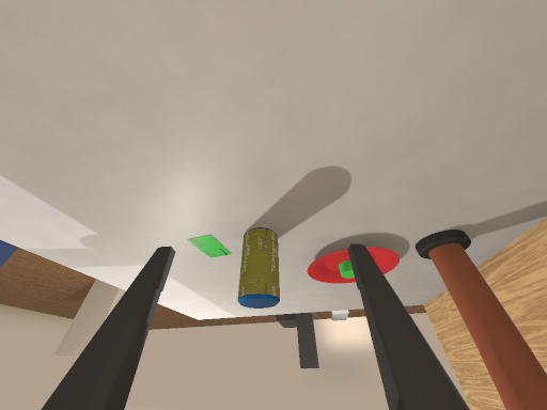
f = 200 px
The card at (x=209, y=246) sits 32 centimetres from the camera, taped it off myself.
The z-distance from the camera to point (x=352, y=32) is 12.2 centimetres.
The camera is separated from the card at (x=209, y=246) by 32 centimetres.
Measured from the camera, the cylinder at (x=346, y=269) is 35.6 centimetres away.
